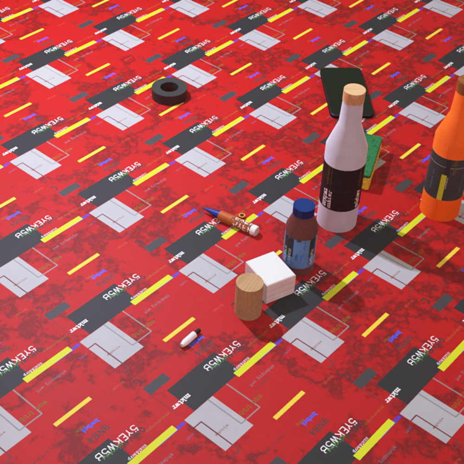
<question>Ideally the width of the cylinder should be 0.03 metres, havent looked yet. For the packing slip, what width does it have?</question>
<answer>0.04 metres</answer>
